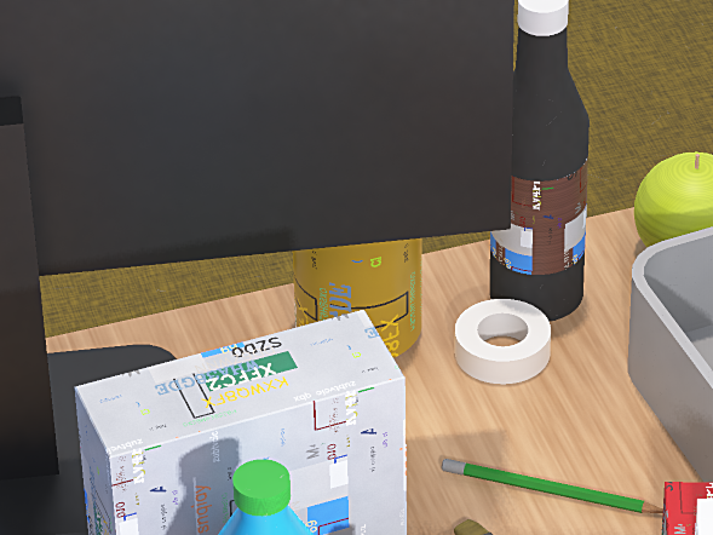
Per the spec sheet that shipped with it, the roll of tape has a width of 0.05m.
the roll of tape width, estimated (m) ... 0.05
